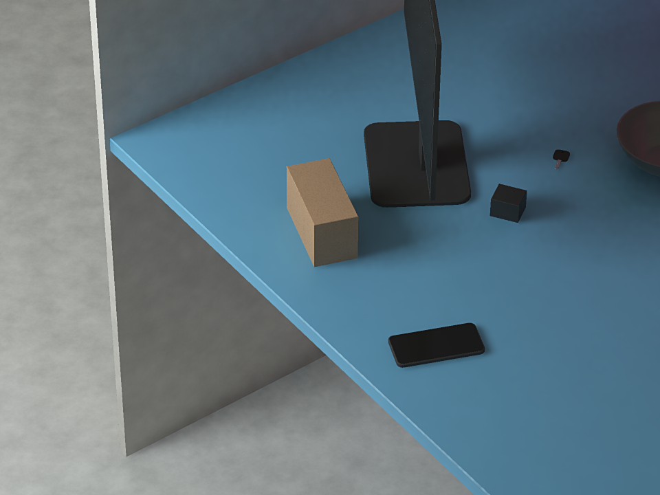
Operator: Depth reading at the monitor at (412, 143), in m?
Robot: ~4.45 meters.
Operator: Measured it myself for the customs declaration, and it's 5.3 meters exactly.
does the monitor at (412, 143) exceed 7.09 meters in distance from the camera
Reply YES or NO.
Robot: NO.
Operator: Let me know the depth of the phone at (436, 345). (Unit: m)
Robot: ~4.85 meters.
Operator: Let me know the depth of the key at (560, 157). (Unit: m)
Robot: ~5.28 meters.
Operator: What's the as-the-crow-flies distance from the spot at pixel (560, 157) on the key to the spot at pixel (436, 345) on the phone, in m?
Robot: ~0.63 meters.
